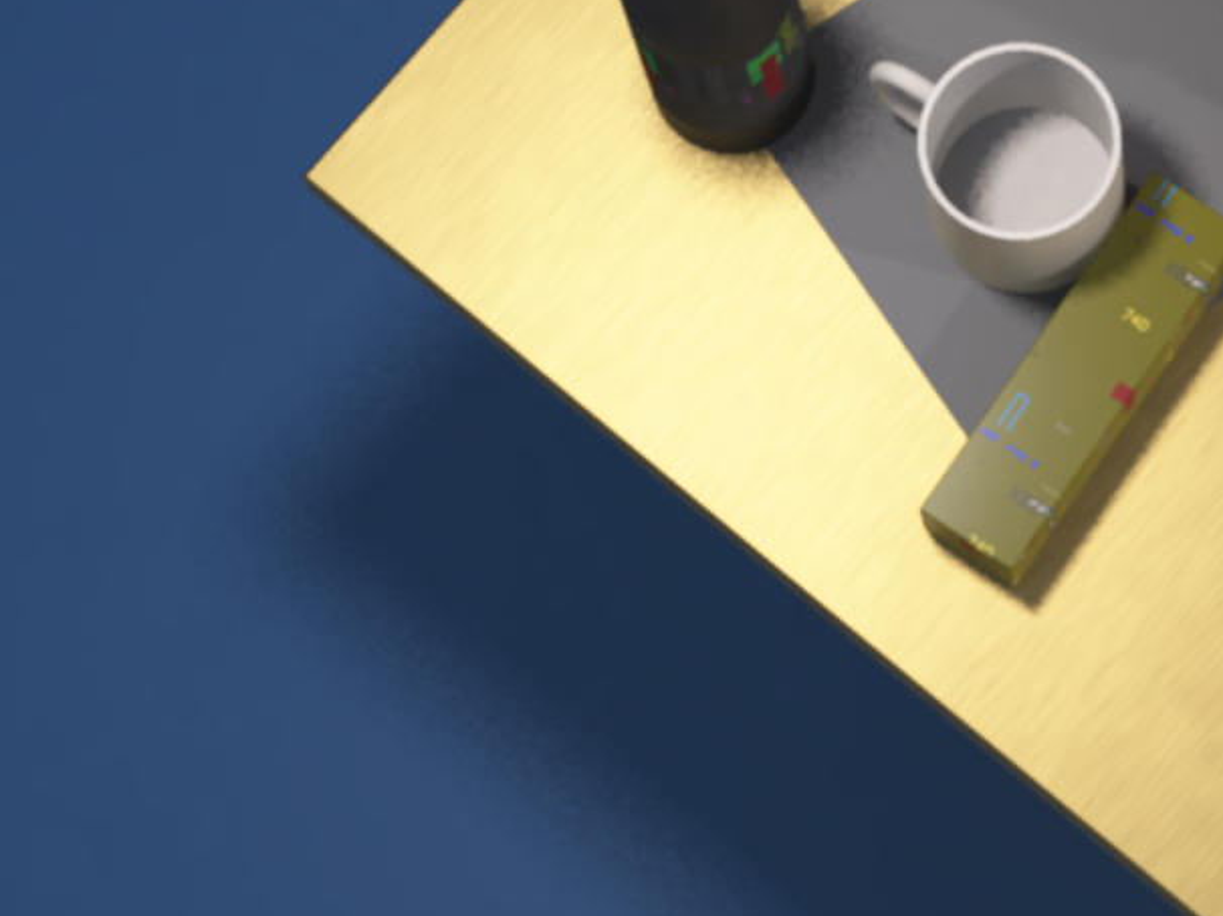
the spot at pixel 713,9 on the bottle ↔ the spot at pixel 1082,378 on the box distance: 0.26 m
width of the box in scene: 0.05 m
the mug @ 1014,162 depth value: 2.91 m
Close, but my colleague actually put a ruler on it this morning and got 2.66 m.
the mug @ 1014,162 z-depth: 2.66 m
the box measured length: 0.17 m
